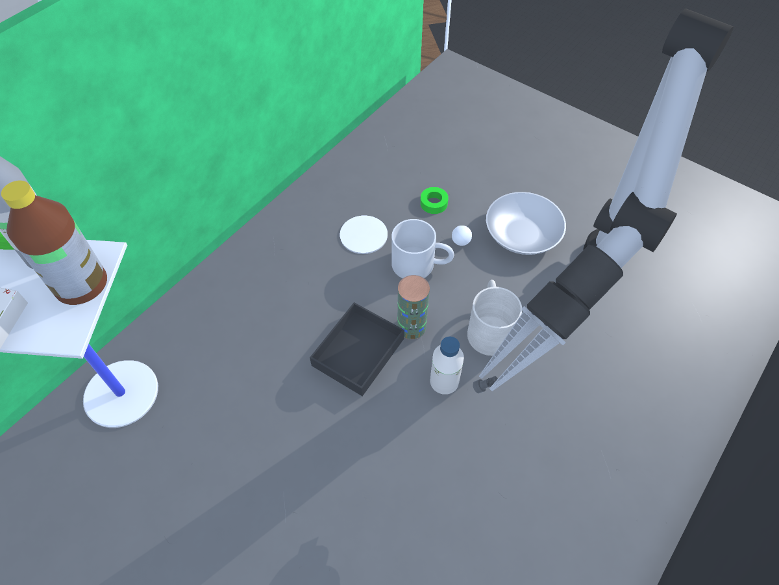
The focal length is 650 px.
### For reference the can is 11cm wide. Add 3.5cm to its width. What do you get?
It works out to 14.5cm.

